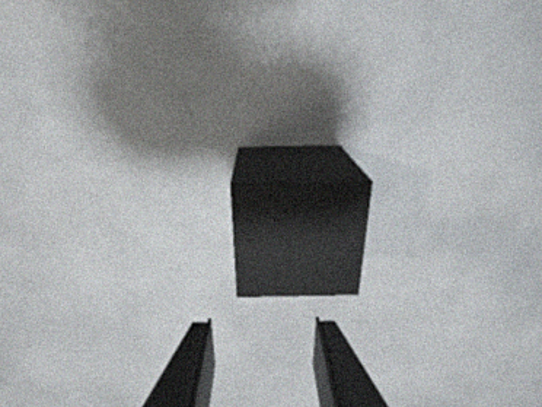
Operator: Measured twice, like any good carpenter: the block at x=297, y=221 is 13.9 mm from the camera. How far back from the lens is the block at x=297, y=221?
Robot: 13.9 mm can't be right. It looks like about 13.9 centimeters.
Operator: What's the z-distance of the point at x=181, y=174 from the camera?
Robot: Around 19 centimeters
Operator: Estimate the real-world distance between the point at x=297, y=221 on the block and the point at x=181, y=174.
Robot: Around 8.6 centimeters
